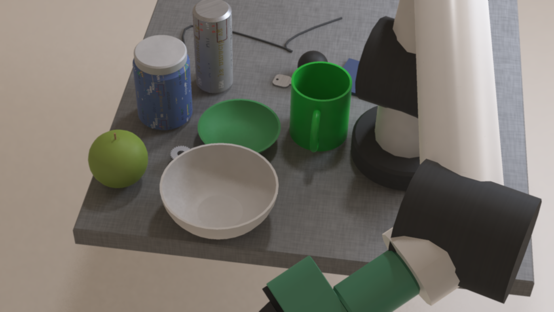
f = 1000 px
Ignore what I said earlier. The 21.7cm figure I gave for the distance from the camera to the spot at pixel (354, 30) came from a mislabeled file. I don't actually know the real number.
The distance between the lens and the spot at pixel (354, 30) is 154.5cm.
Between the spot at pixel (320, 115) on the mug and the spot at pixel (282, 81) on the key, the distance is 17.5cm.
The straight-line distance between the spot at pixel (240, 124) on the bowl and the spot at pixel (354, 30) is 27.7cm.
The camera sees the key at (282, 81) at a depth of 145.3cm.
